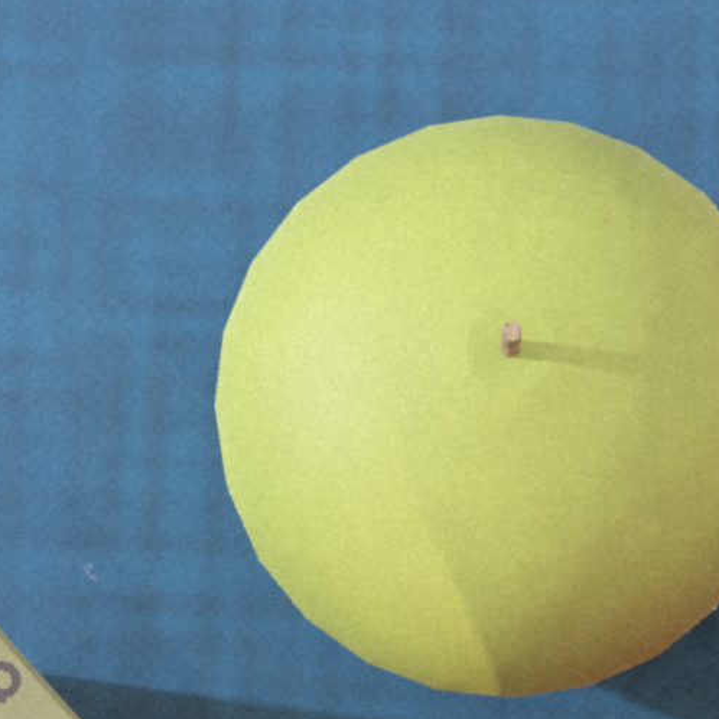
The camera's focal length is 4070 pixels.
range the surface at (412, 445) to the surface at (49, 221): 10 centimetres.
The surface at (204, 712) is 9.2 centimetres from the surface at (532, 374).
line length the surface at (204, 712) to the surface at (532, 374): 9.2 centimetres.
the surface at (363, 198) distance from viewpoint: 53.3 centimetres.
